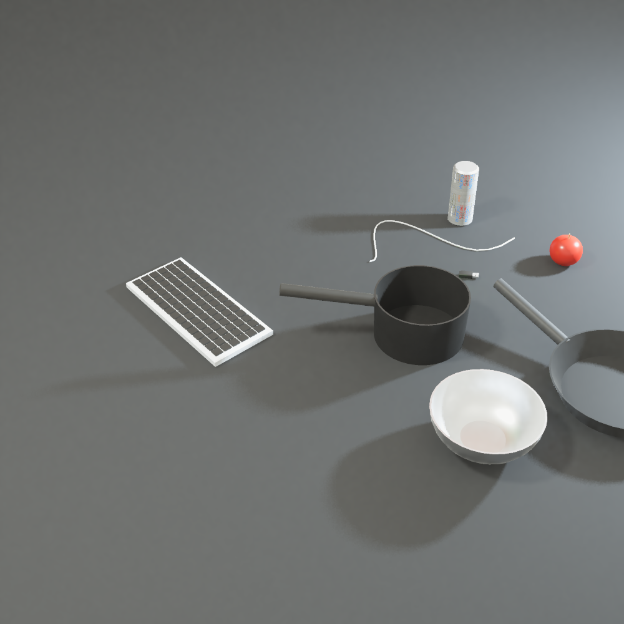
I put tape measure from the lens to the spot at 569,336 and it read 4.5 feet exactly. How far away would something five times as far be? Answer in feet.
22.5 feet
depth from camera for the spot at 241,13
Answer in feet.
about 8.1 feet
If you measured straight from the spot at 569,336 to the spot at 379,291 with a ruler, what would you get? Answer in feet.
about 1 foot
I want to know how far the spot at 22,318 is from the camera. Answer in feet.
about 4.7 feet
